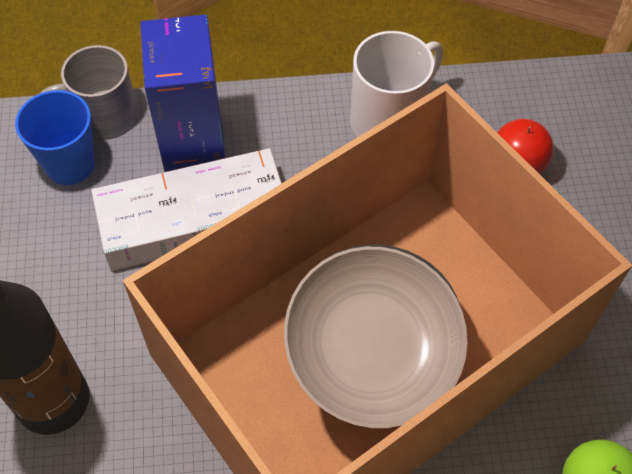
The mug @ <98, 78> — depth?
I'd estimate 45.4 in.
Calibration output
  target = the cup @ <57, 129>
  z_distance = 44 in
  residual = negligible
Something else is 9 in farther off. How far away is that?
That would be 53 in.
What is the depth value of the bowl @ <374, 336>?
37.3 in from the camera.
